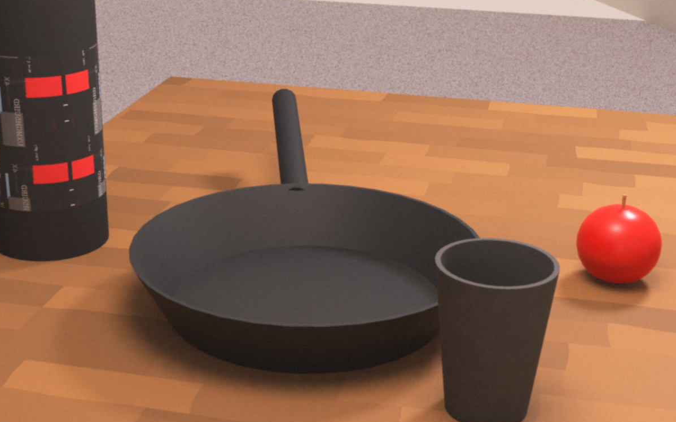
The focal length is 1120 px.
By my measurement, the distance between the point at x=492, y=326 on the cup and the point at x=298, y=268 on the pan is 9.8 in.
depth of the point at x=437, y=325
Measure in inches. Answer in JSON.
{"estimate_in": 28.1}
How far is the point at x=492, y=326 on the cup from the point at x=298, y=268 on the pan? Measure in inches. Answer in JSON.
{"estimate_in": 9.8}
